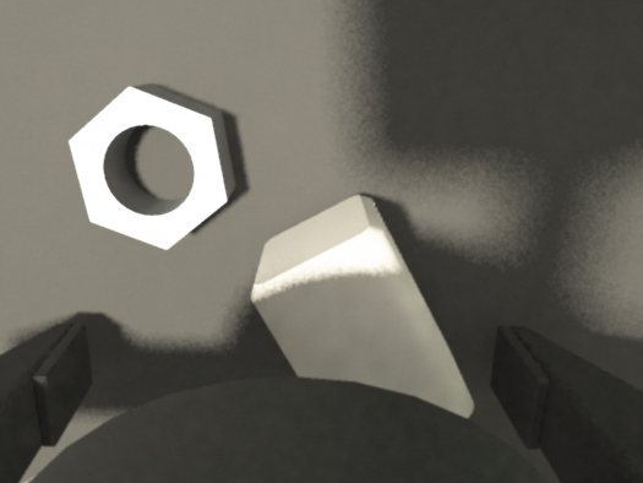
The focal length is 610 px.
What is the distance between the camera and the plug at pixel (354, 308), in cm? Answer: 9.8 centimetres
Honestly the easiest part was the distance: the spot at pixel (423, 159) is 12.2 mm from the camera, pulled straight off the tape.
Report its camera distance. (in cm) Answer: That 12.2 mm doesn't fit this picture. I'd estimate 12.2 centimetres.
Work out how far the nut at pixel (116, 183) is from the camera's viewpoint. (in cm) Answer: 11.4 centimetres
